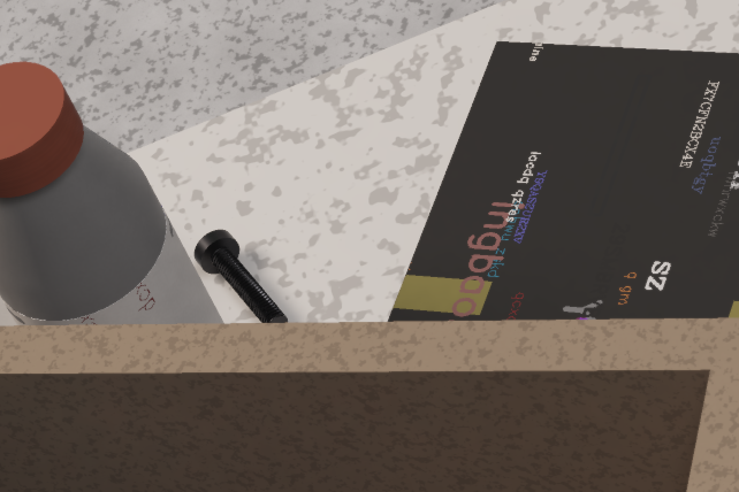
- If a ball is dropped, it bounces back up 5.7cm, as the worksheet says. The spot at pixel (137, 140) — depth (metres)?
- approx. 2.144m
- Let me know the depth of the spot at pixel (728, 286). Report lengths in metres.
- approx. 0.894m
